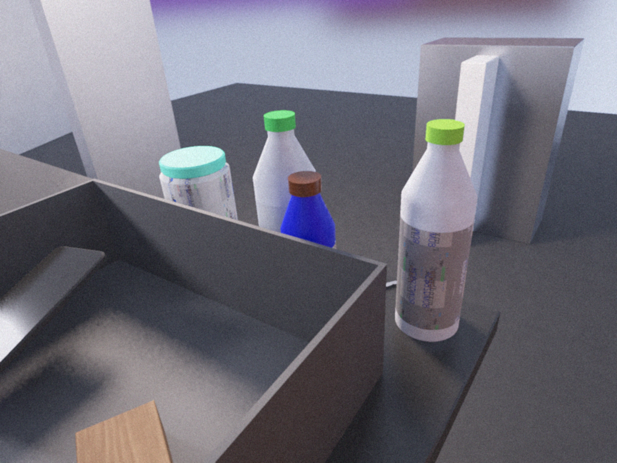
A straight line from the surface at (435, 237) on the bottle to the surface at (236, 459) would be 0.237 m long.
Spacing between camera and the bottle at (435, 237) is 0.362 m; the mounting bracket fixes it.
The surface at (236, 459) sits 0.213 m from the camera.
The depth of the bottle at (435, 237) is 0.362 m.
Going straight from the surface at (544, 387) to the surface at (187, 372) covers 1.297 m.
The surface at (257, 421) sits 0.222 m from the camera.
